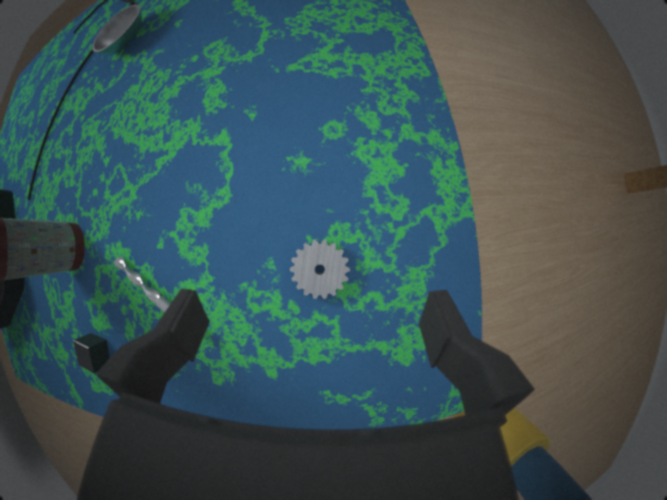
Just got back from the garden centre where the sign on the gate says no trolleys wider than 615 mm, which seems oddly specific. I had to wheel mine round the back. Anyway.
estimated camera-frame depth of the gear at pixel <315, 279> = 186 mm
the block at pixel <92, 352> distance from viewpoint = 166 mm
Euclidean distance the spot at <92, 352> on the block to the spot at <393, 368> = 300 mm
